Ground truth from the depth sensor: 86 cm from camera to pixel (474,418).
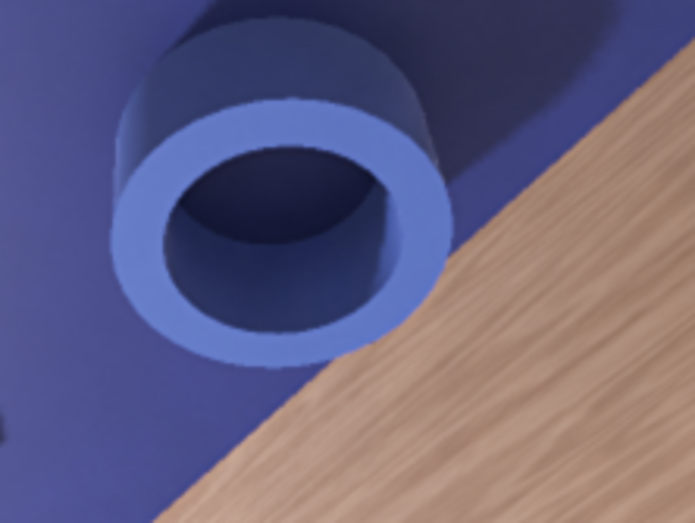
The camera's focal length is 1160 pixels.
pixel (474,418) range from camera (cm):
86
